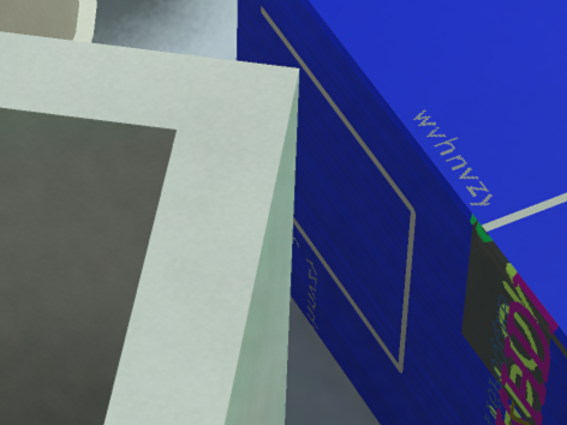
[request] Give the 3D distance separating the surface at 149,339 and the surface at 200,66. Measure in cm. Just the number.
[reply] 4.6
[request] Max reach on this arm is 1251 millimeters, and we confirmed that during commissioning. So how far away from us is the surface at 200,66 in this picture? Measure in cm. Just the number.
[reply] 38.5
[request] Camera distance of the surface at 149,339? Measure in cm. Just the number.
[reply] 35.4
